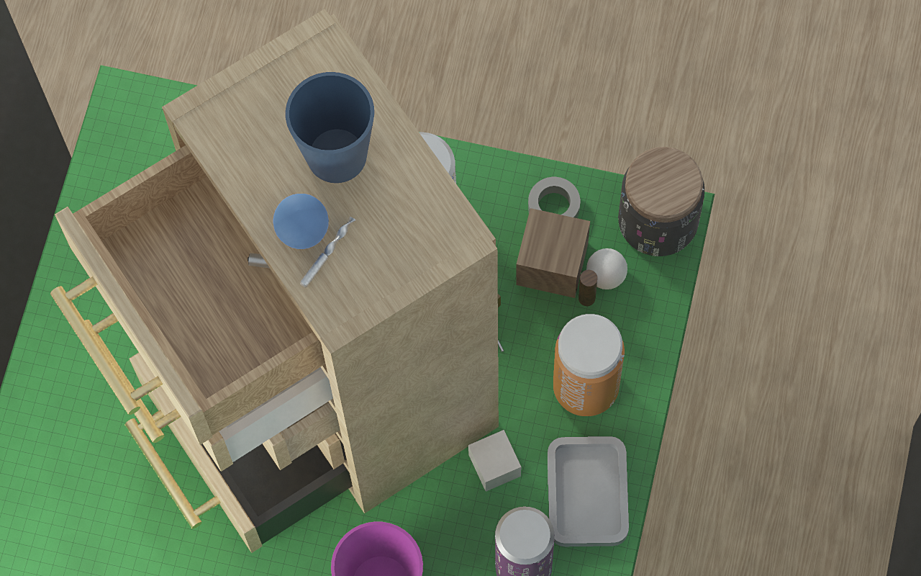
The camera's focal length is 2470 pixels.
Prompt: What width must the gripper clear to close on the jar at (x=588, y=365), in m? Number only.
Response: 0.06

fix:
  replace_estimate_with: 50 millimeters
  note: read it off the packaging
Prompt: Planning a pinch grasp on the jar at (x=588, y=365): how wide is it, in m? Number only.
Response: 0.05

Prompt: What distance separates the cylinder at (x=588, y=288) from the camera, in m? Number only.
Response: 1.9

